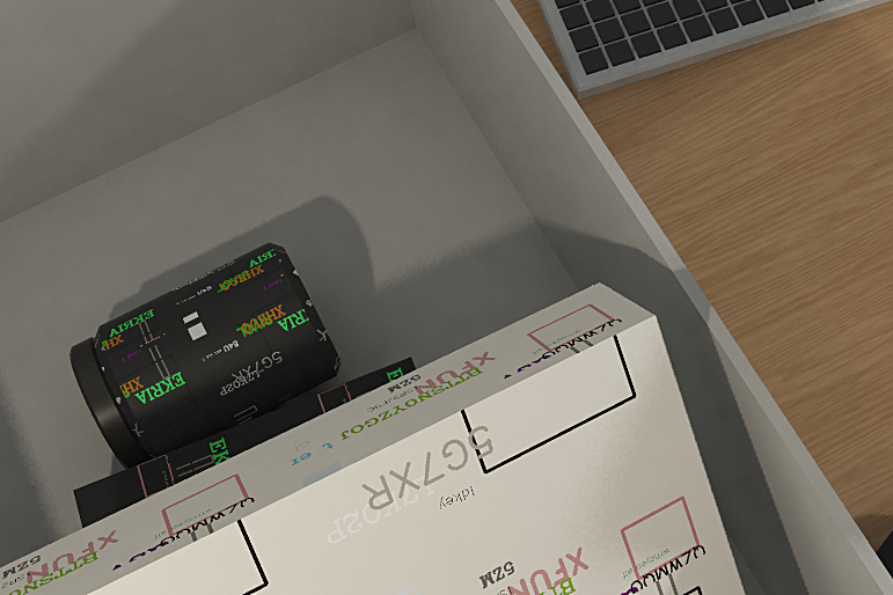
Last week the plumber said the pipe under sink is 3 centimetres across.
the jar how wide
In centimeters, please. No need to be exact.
8
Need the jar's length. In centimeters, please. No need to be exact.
13
